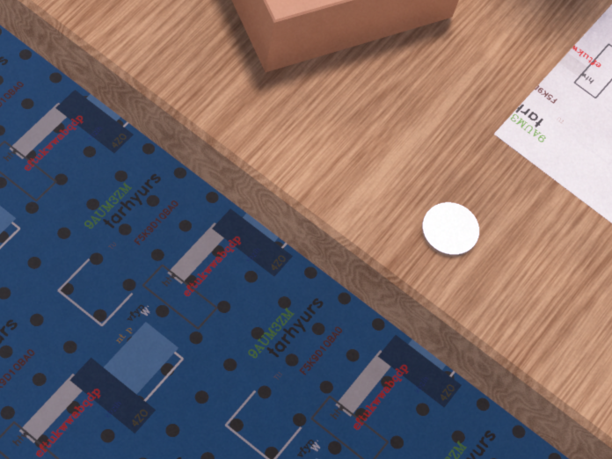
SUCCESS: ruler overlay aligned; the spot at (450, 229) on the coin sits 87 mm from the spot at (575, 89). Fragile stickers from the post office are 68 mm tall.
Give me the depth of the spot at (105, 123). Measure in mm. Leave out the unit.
1559
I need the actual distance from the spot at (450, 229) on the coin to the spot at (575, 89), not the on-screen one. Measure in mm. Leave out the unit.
87
